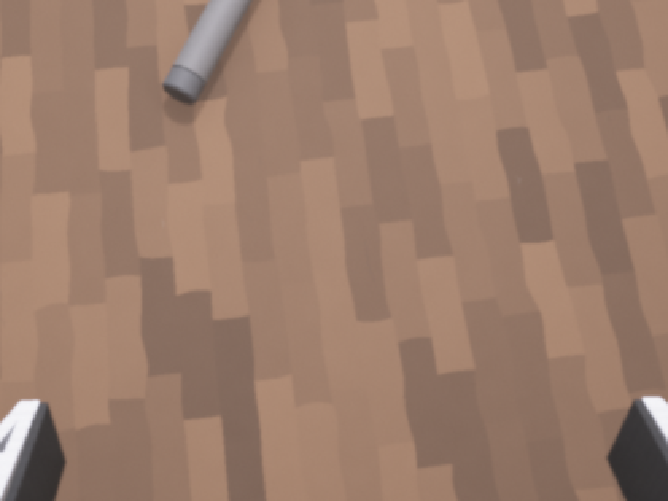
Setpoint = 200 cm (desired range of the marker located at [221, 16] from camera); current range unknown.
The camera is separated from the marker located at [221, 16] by 29.4 cm.
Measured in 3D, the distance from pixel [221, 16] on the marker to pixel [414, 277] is 14.6 cm.
